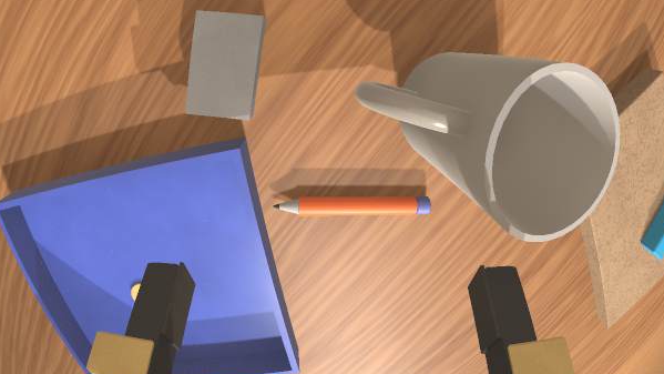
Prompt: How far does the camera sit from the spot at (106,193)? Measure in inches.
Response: 7.9 inches

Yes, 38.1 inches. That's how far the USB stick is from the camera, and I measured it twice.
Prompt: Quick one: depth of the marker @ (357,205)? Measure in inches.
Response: 8.4 inches

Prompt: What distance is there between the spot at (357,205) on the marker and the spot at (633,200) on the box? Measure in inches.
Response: 9.5 inches

